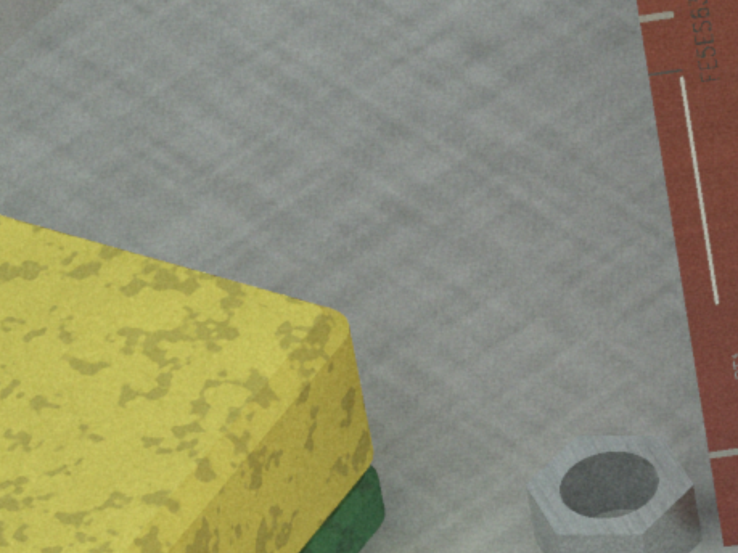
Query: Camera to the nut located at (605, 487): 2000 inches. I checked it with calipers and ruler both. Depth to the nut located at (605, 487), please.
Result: 2000 inches can't be right. It looks like about 29.7 inches.
